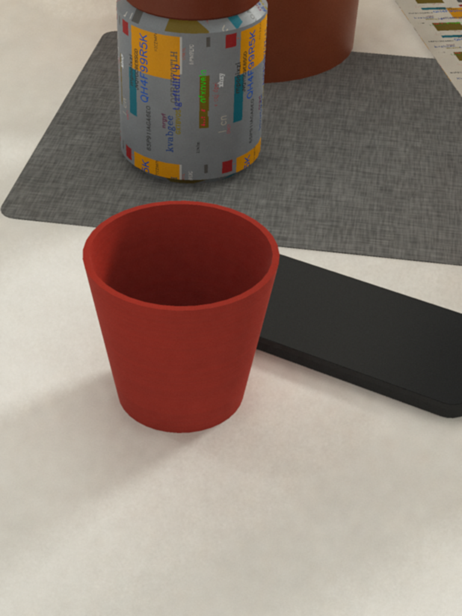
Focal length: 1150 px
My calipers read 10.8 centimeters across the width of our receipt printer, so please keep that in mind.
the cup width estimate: 7.7 centimeters
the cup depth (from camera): 48 centimeters
